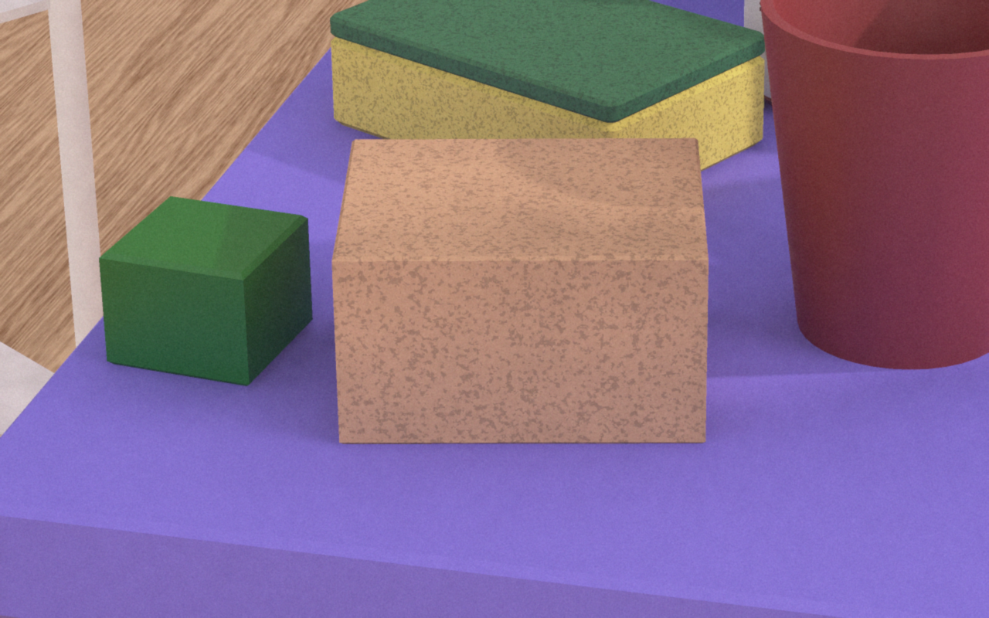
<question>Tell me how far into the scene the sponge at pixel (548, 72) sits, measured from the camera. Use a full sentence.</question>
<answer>The distance between the lens and the sponge at pixel (548, 72) is 82.7 cm.</answer>
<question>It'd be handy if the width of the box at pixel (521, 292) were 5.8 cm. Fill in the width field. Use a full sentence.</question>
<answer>The box at pixel (521, 292) has a width of 8.3 cm.</answer>
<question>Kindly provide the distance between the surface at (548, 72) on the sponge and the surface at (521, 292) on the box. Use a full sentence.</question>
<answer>From the surface at (548, 72) on the sponge to the surface at (521, 292) on the box it is 14.8 cm.</answer>
